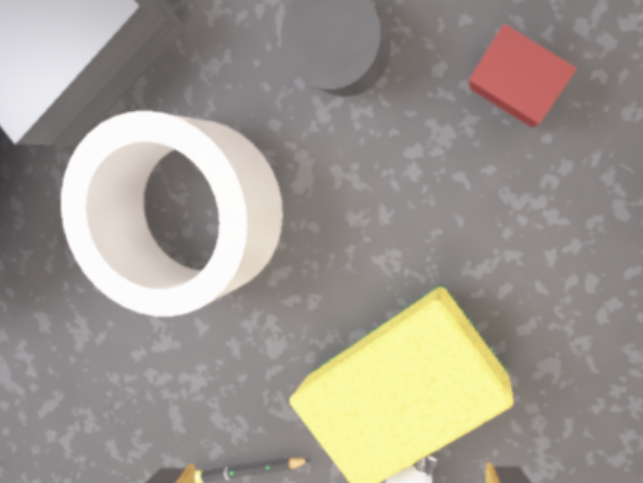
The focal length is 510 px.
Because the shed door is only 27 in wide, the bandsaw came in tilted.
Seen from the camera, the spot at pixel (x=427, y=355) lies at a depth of 9.8 in.
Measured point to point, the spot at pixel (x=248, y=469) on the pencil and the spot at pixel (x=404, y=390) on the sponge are 5.2 in apart.
